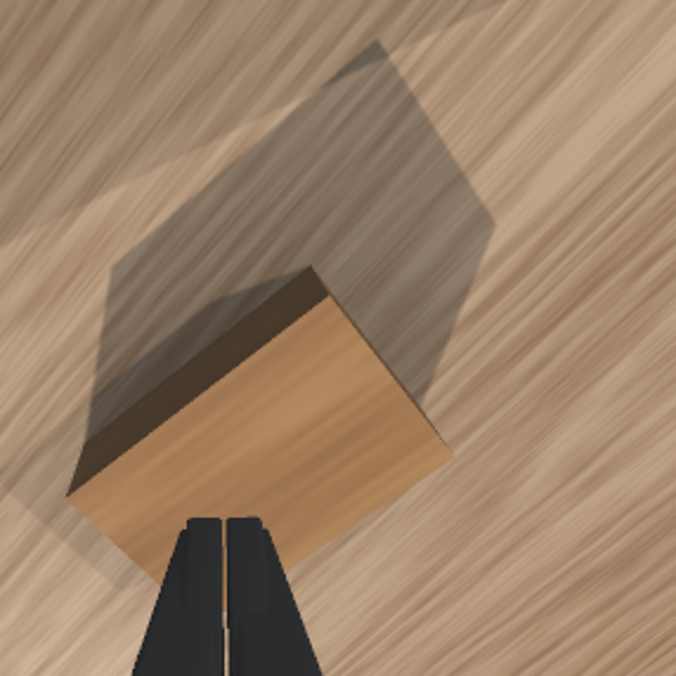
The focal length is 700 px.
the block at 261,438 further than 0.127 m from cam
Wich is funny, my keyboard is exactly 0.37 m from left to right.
Yes.
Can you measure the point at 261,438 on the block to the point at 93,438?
0.055 m.
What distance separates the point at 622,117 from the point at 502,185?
0.032 m.
